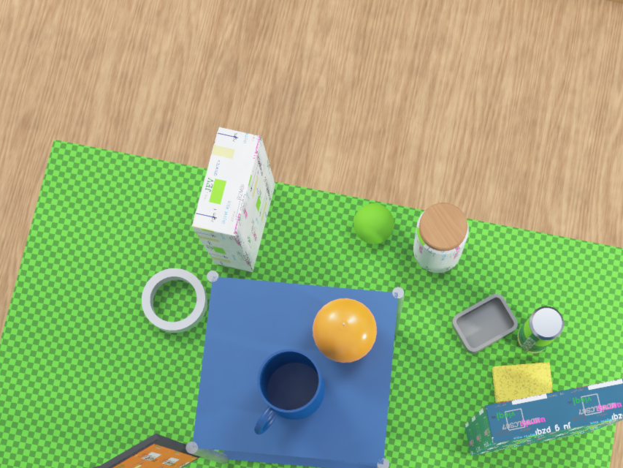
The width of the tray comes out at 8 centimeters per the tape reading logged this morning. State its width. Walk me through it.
True size: about 8.0 cm (your figure)
There's nothing to calculate: the width is 8.0 cm.
